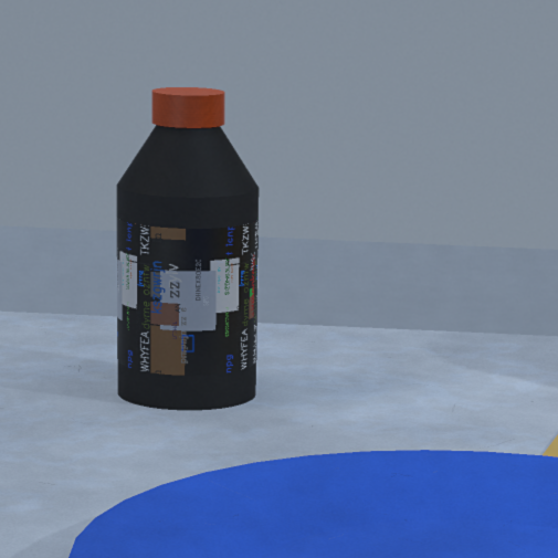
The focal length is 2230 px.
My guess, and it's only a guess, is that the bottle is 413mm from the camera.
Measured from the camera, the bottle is 908mm away.
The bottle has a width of 58mm.
